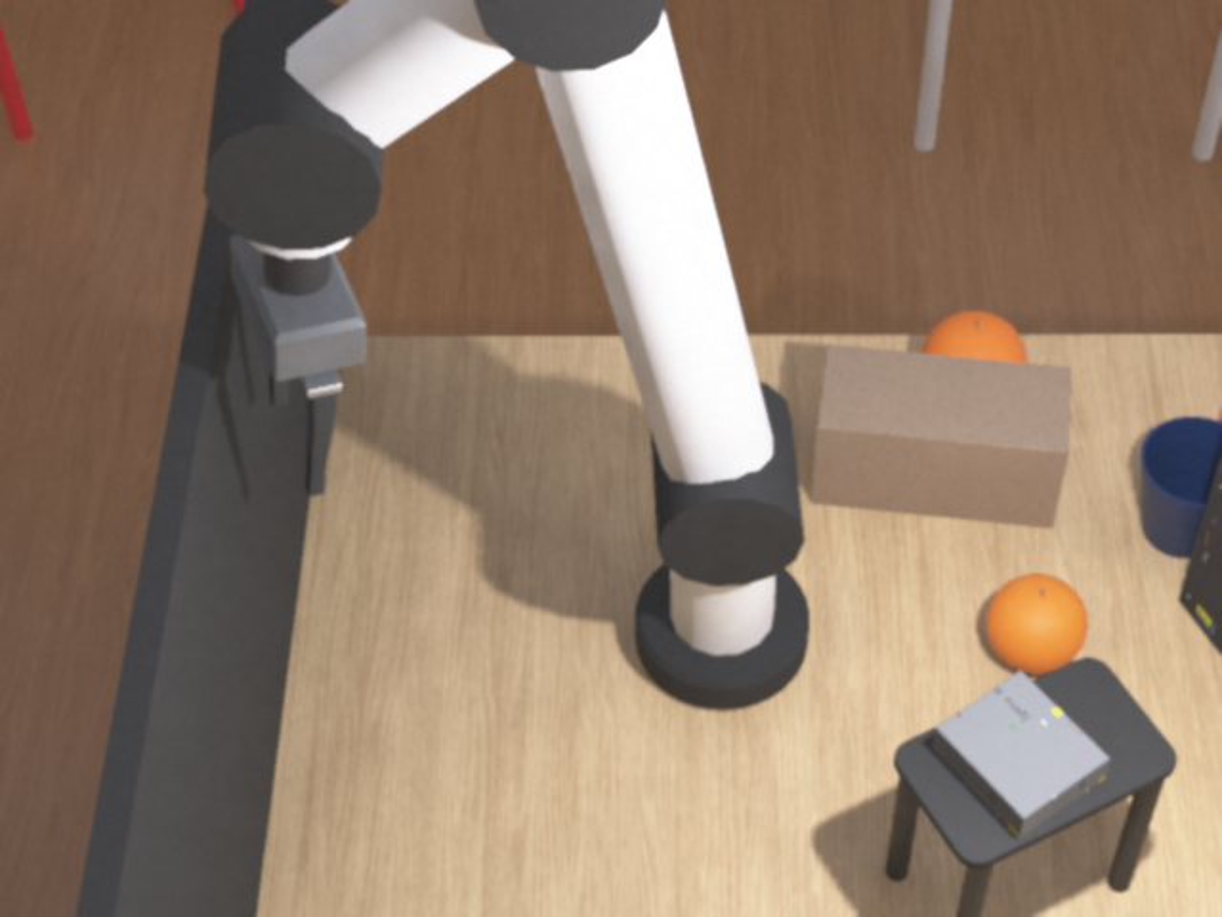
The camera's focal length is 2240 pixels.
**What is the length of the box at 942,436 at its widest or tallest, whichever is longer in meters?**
0.19 m

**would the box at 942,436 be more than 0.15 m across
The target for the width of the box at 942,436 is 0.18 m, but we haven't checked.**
No

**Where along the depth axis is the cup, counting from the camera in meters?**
1.72 m

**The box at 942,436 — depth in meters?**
1.67 m

